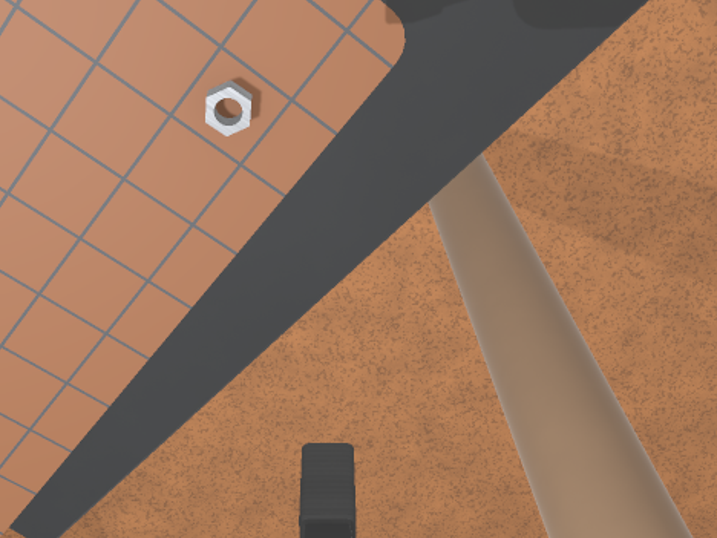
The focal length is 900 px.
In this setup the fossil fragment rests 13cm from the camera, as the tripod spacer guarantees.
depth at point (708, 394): 160cm.
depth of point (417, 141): 41cm.
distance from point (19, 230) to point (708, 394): 142cm.
